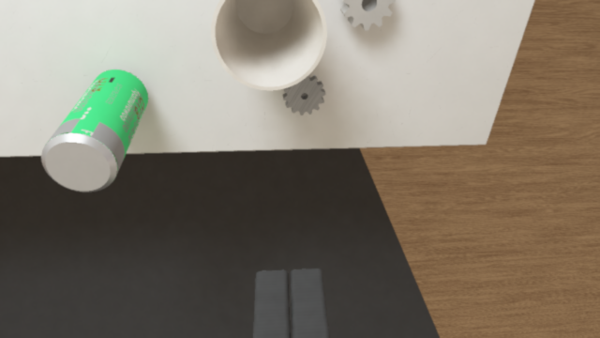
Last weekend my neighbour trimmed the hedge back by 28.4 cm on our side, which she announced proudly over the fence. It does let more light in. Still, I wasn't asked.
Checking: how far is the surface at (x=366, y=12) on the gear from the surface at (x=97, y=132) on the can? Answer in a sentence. I'd say 25.3 cm.
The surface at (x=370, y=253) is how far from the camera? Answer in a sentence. It's 82.7 cm away.
